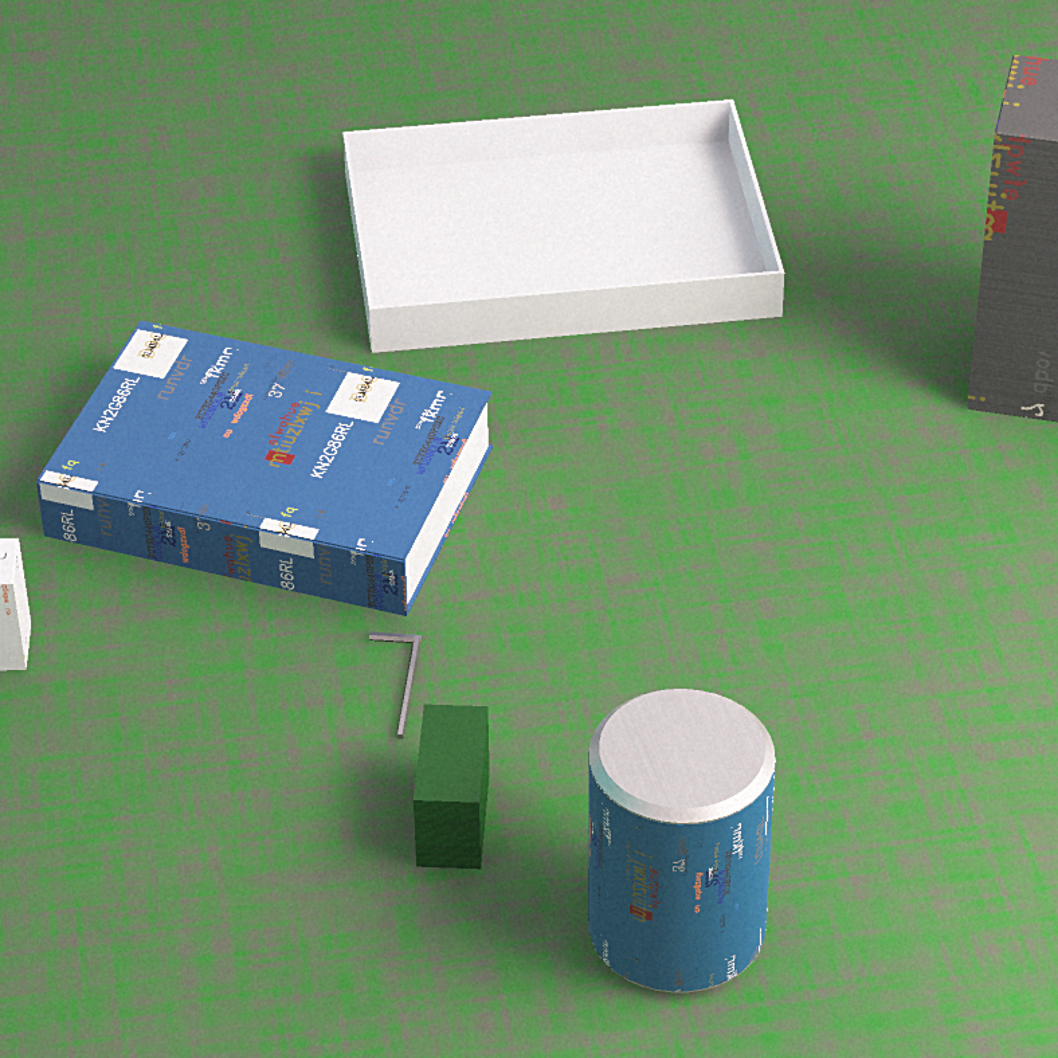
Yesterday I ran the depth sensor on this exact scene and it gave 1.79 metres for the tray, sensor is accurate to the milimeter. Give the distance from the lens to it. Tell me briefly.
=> From what you told me, 1.79 metres.
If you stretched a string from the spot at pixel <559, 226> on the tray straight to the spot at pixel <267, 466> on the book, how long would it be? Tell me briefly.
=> Straight line: 0.27 metres.
